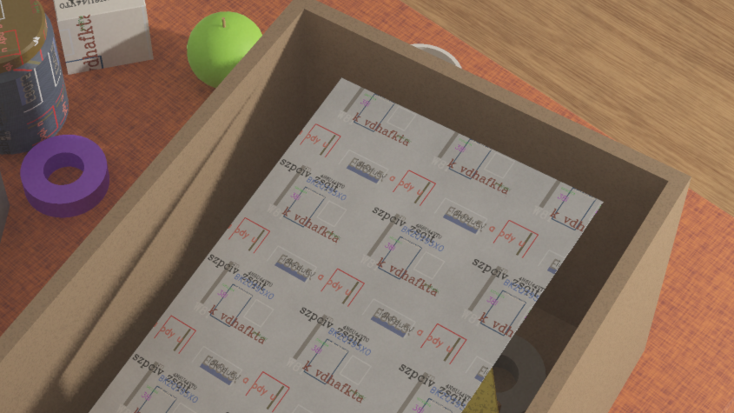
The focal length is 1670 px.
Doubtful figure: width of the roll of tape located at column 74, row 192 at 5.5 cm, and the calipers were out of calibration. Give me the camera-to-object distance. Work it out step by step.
Physical span ≈ 6.6 cm
Edge pixels: (23, 186), (107, 165)
Span in the image = √((107 − 23)² + (186 − 165)²) = 87 px
Distance from the camera = focal length × physical span ÷ span in the image = 1670 × 6.6 ÷ 87 = 126.7 cm
